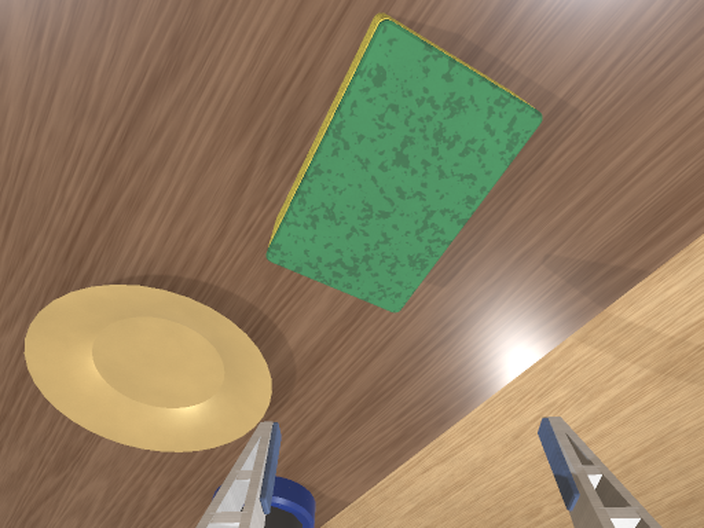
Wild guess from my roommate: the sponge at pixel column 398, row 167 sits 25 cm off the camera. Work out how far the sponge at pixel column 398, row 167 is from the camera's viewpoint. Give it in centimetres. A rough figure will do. About 18 cm.
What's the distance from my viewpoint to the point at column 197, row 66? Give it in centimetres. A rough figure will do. About 20 cm.
